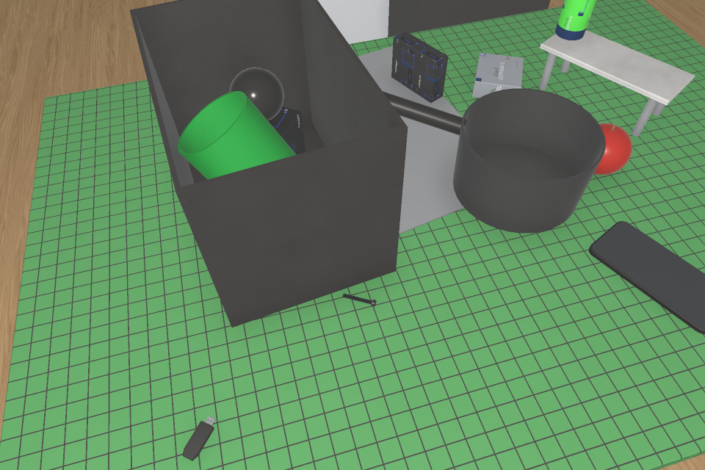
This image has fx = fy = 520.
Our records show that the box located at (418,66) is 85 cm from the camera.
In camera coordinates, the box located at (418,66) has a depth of 85 cm.
